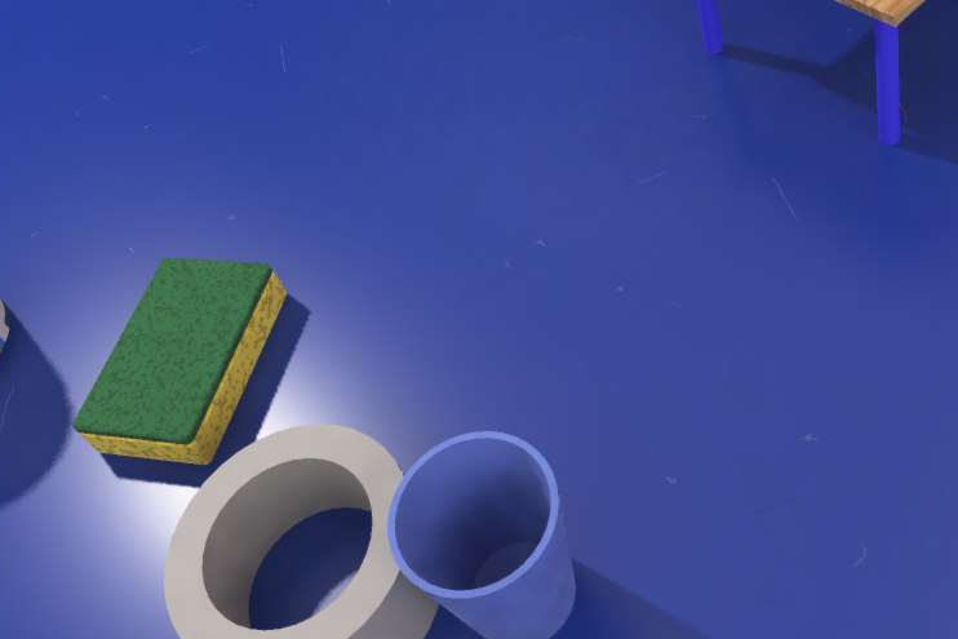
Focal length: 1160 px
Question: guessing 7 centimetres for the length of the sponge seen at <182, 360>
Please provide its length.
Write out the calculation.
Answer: Depth: about 60.9 cm
Edges: (136, 456), (223, 261)
Size in the image = sqrt((223 - 136)^2 + (456 - 261)^2) = 214 px
Real size = depth * size in the image / focal length = 60.9 * 214 / 1160 = 11.2 cm
